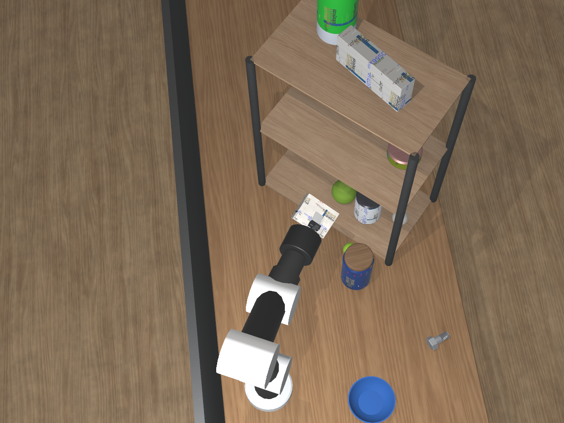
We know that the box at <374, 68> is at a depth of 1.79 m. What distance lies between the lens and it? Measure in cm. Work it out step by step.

Distance from the camera: about 179.0 cm (given)
No estimate is needed, so the answer is 179.0 cm.
